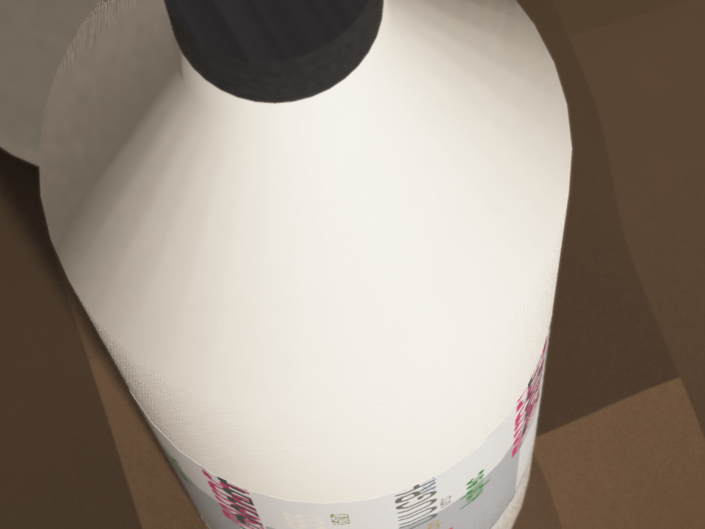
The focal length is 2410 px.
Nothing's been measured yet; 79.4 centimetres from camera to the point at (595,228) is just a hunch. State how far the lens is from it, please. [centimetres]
63.3 centimeters

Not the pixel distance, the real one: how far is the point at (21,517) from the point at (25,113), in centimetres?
10.7 centimeters

